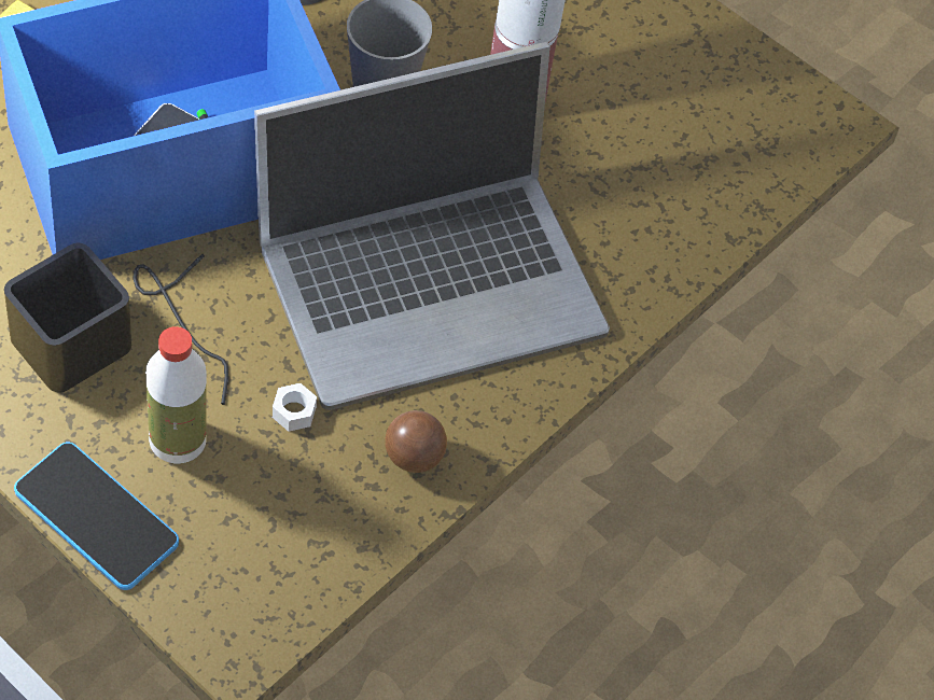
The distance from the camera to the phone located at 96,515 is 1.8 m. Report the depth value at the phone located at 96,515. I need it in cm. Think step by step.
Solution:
Depth = 180.0 cm (from the question)
No estimate is needed, so the answer is 180.0 cm.
